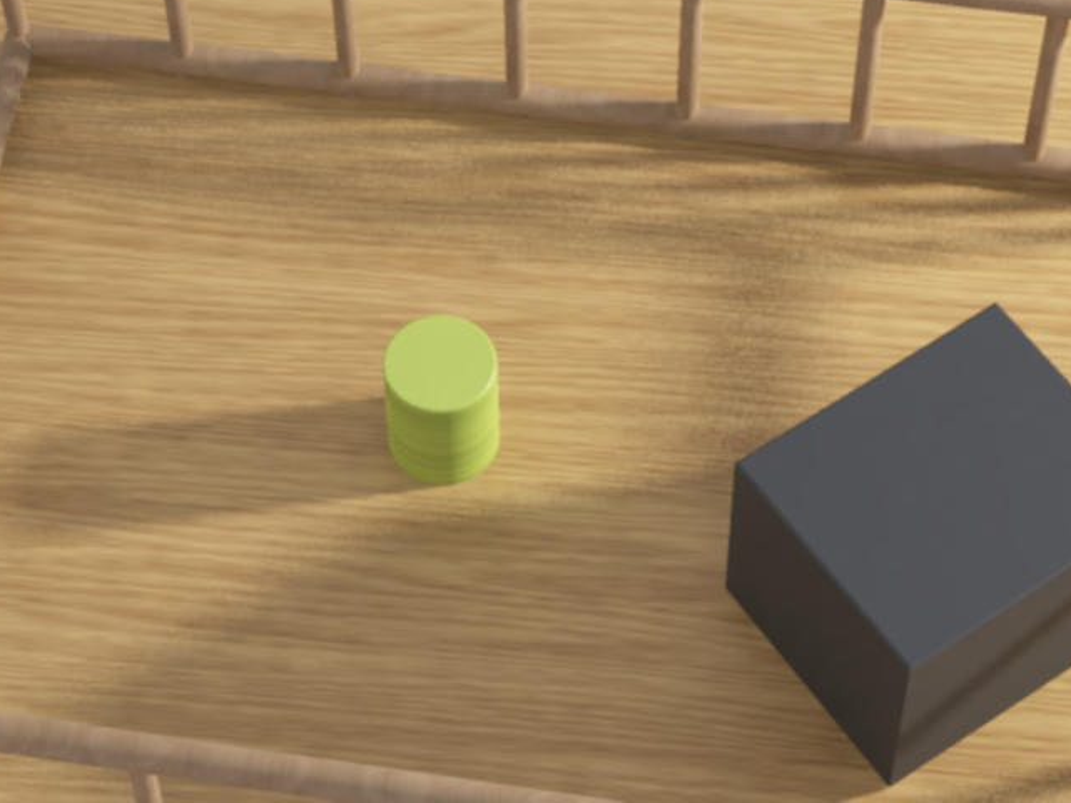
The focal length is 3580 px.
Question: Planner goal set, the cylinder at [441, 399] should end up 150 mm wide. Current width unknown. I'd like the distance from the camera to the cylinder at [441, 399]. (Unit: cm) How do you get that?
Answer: Actual size ~ 2.9 cm
Edge pixels: (385, 402), (497, 398)
Size in the image = sqrt((497 - 385)**2 + (402 - 398)**2) = 112 px
Distance = focal length * actual size / size in the image = 3580 * 2.9 / 112 = 92.7 cm
